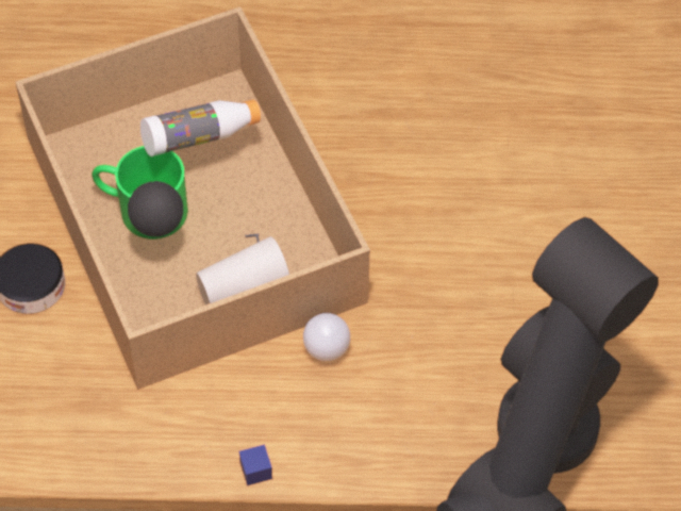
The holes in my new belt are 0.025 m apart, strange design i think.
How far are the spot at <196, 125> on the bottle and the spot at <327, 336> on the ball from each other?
approximately 0.31 m
